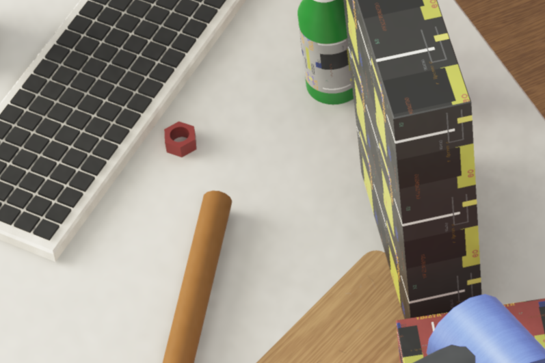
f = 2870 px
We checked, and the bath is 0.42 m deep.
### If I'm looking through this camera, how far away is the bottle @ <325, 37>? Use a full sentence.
The distance between the lens and the bottle @ <325, 37> is 2.39 m.

